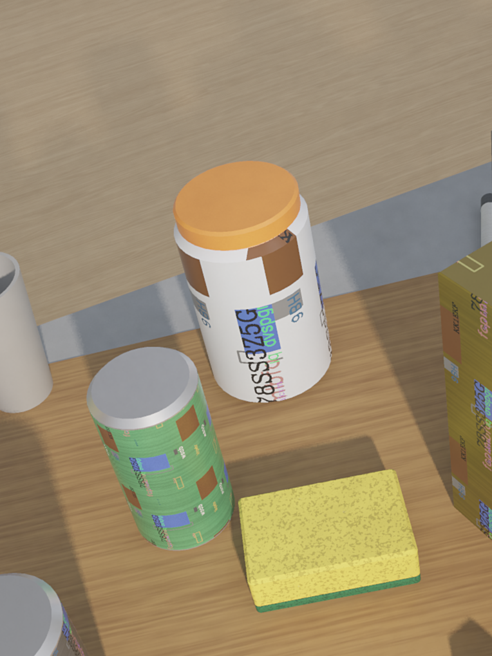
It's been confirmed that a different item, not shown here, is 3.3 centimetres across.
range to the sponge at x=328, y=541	57.7 centimetres
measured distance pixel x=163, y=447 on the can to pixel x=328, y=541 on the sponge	11.1 centimetres
